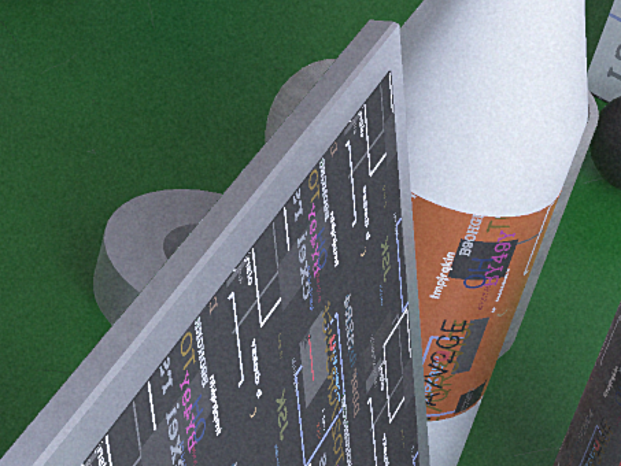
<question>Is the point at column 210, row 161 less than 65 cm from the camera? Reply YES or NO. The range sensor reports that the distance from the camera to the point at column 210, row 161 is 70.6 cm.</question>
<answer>NO</answer>
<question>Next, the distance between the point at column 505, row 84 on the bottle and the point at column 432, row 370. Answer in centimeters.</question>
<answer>8.5 cm</answer>
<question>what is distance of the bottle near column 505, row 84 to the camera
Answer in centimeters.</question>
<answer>51.2 cm</answer>
